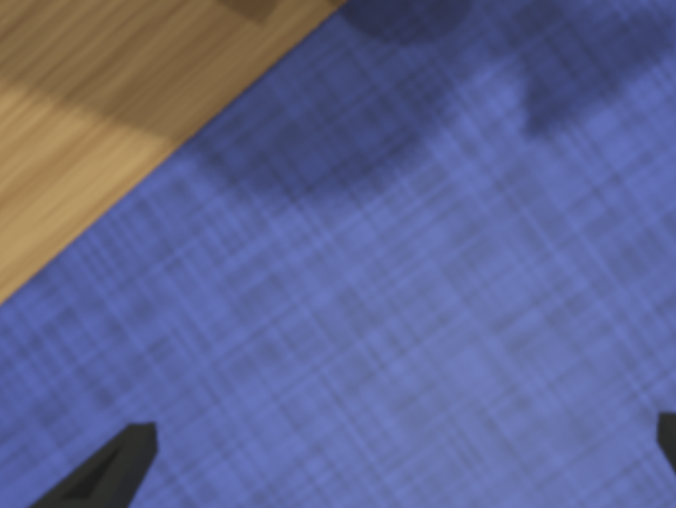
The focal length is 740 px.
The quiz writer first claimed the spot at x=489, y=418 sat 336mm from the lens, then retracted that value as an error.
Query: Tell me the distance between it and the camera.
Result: 284mm
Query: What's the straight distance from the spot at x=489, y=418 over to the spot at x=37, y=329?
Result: 176mm
